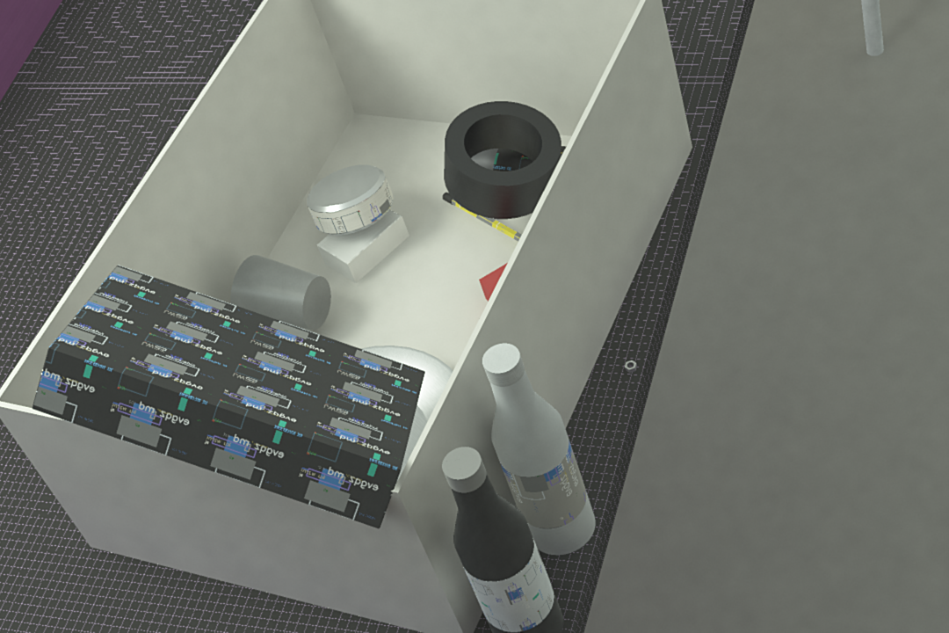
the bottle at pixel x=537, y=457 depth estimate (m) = 1.42
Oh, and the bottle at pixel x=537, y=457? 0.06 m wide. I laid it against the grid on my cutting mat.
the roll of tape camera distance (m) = 1.78
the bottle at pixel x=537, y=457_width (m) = 0.06
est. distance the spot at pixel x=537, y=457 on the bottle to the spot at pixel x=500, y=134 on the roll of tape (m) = 0.45
